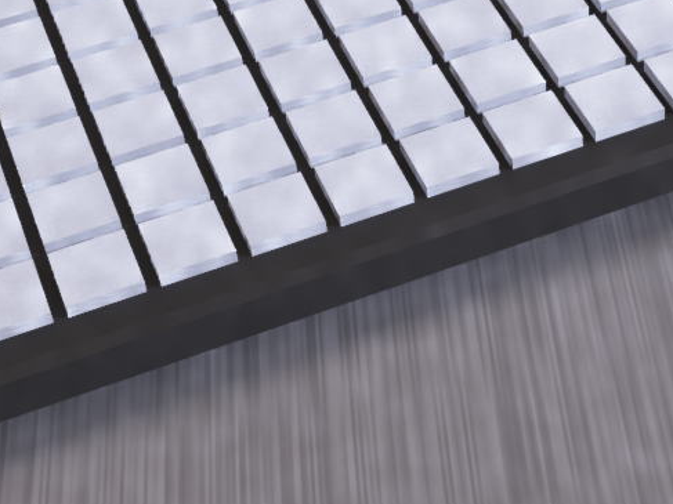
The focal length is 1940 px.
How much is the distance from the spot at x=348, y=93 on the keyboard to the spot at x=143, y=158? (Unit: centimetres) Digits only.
4.6
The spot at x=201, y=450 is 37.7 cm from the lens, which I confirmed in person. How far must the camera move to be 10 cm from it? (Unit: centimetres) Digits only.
27.7
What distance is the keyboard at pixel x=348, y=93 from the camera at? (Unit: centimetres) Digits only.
41.9
